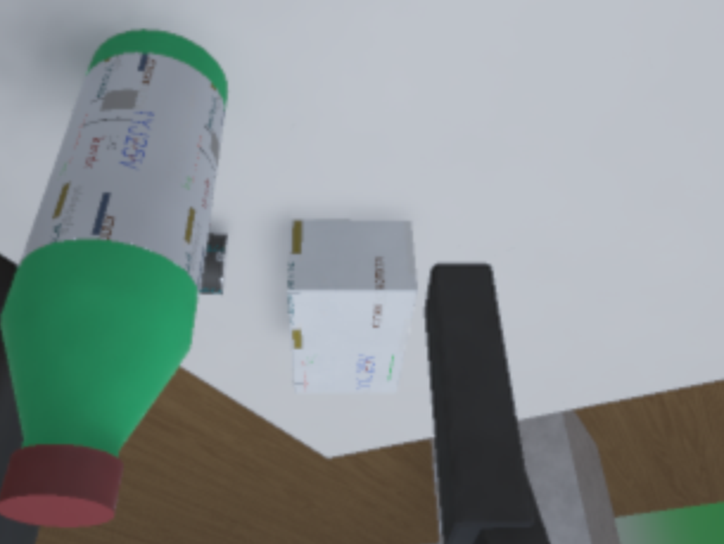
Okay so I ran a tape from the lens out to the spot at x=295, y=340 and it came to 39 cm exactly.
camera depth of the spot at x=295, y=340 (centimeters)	39
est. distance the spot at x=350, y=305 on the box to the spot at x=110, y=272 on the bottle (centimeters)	17.1
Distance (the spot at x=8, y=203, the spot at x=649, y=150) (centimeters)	32.5
